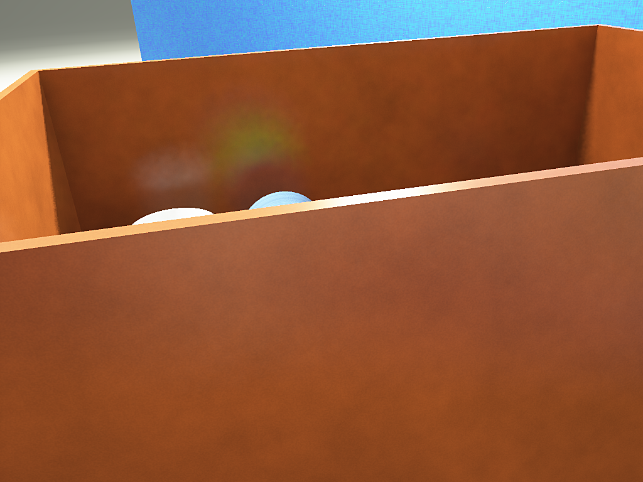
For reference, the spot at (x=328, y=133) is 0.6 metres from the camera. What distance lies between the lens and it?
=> 0.6 metres
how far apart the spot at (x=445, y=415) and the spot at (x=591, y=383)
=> around 0.078 metres
